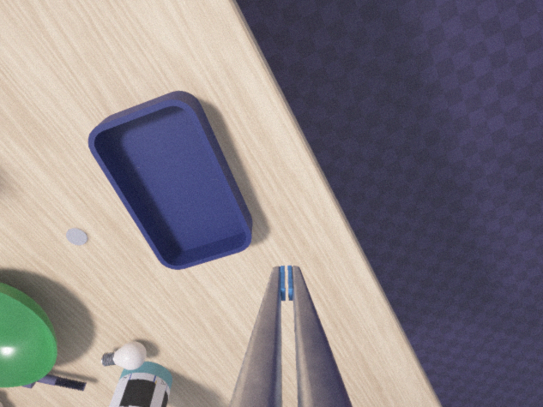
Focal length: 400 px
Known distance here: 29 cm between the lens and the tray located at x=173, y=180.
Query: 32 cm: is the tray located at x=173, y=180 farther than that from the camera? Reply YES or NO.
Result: NO
